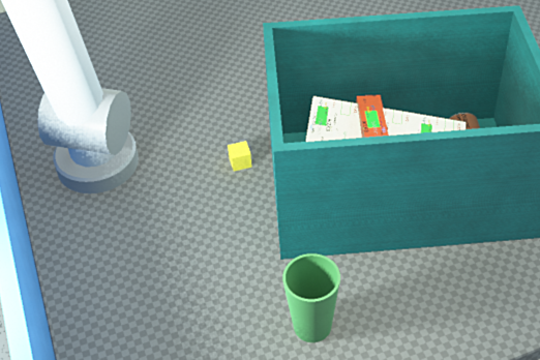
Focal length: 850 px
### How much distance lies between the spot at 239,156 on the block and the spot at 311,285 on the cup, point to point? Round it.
11 in.

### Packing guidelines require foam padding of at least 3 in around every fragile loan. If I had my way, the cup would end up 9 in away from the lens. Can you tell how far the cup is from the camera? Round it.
43 in.

